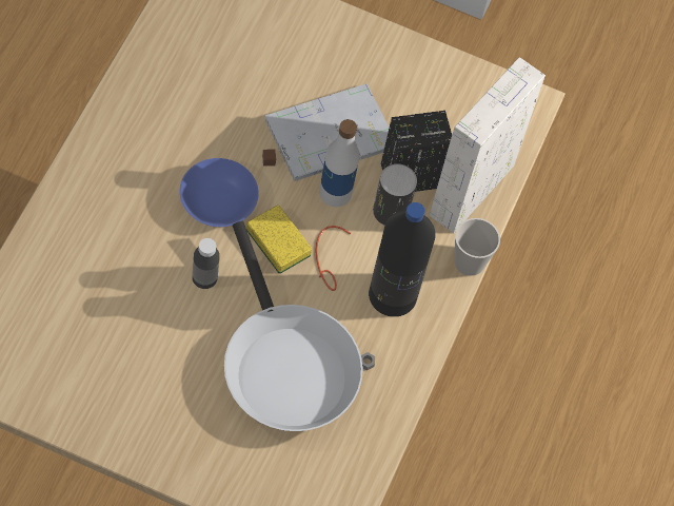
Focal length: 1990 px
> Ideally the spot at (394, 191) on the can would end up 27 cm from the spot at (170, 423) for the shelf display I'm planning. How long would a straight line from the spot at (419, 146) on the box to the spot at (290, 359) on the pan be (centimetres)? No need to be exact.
44 cm
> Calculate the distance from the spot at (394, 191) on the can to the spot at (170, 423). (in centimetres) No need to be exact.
57 cm
